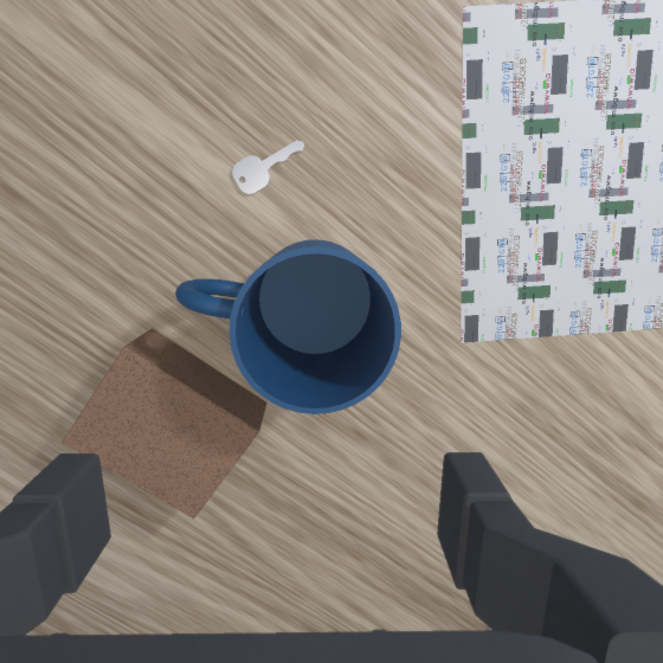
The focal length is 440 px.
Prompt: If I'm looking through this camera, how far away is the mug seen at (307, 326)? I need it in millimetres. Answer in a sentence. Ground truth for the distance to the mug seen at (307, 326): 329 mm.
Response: It's 329 mm.

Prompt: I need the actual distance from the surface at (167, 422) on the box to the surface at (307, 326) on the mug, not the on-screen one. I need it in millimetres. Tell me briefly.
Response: Straight line: 116 mm.

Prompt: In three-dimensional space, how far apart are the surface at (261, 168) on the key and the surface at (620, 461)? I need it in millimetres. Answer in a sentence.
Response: It comes to 371 mm.

